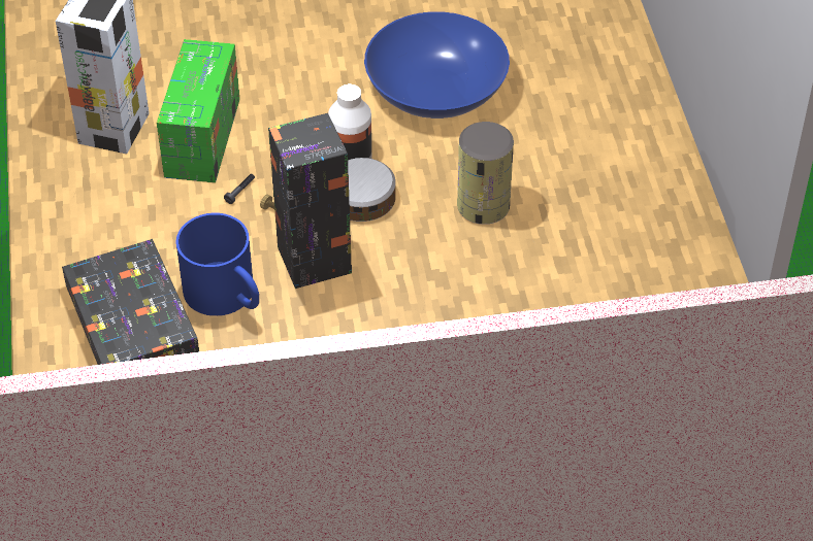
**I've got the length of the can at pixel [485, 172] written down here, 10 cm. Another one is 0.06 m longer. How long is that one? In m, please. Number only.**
0.16

